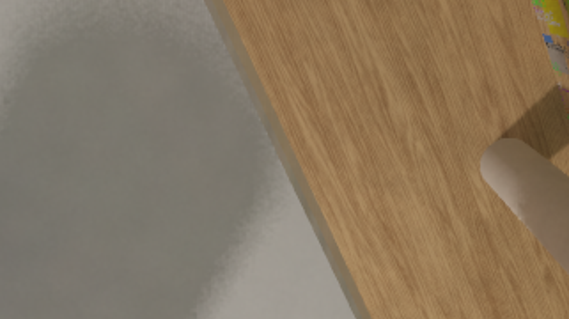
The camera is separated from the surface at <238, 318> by 225mm.
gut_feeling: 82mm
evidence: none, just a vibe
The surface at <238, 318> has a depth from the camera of 225mm.
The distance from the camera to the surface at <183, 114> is 204mm.
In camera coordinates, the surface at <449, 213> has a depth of 1125mm.
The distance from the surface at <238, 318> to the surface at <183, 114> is 76mm.
